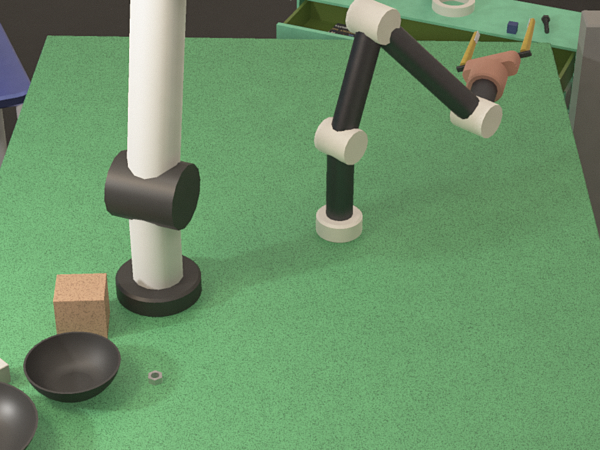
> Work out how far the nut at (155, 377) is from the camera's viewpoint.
7 ft.
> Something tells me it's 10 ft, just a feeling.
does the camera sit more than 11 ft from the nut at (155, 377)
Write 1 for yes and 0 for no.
0
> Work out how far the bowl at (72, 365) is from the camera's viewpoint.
7 ft.
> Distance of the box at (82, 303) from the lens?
7 ft.
